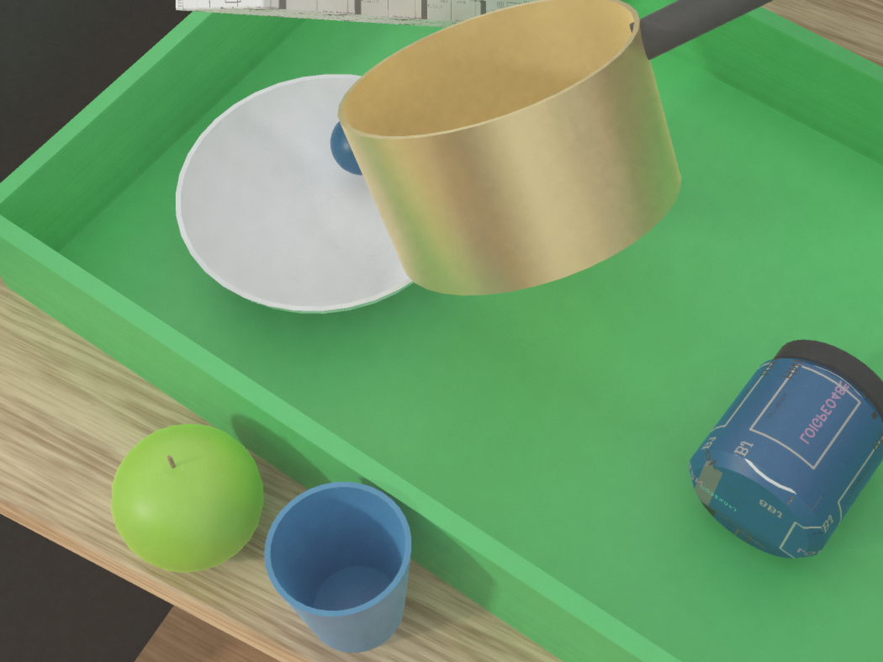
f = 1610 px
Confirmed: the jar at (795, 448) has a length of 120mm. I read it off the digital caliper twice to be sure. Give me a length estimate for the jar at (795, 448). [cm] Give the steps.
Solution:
Real size ≈ 12.0 cm (given)
There's nothing to calculate: the length is 12.0 cm.
